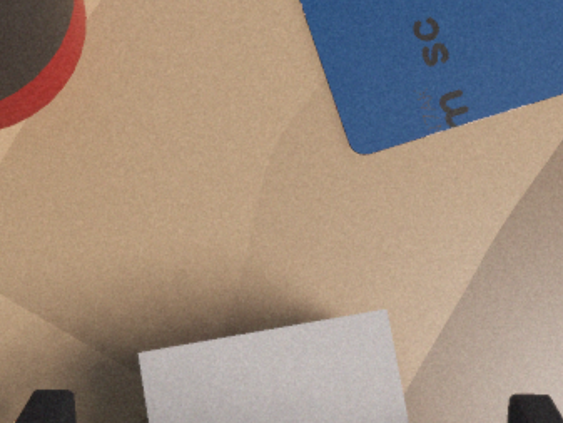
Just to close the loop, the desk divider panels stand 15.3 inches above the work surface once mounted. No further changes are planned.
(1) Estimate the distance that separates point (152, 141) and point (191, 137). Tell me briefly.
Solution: Somewhere around 0.3 inches.
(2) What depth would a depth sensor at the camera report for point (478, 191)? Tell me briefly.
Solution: Approximately 6.8 inches.
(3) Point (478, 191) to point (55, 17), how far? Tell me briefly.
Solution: Approximately 3.4 inches.
